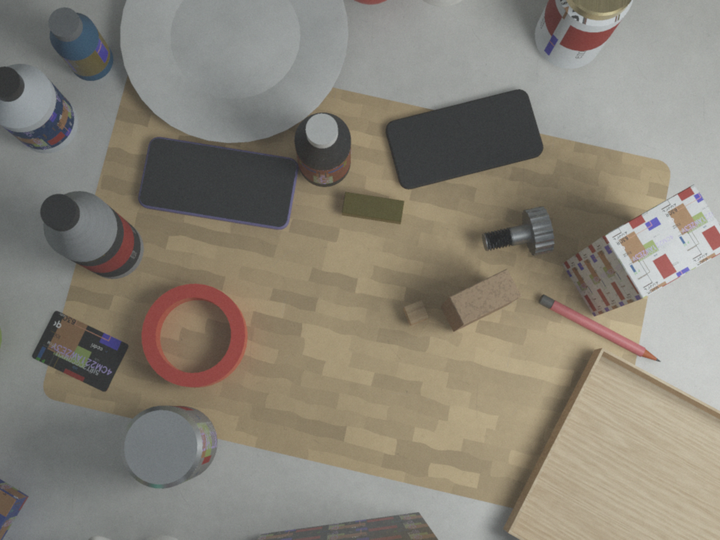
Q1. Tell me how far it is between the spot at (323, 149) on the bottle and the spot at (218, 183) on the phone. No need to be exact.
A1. 15 centimeters

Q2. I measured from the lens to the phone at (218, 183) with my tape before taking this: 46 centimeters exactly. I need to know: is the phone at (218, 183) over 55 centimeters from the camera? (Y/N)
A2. N

